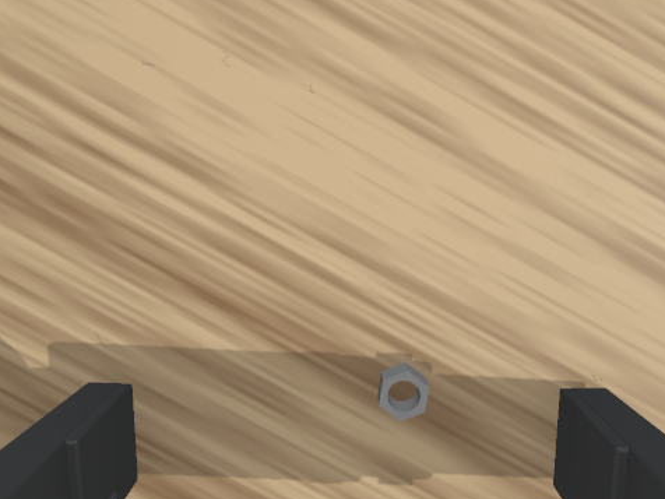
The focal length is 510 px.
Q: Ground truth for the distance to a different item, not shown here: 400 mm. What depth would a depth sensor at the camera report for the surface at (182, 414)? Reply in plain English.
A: About 114 mm.
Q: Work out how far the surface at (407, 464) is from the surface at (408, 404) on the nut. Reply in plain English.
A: About 15 mm, straight-line.
